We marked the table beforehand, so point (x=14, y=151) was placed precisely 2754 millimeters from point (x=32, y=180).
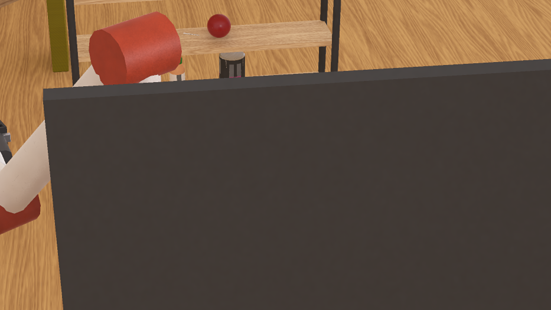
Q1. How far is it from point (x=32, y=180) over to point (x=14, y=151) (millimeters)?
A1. 2754

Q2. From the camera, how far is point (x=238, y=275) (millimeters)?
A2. 1178

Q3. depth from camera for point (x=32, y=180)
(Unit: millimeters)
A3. 1780

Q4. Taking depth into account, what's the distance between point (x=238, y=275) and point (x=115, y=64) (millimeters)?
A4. 527

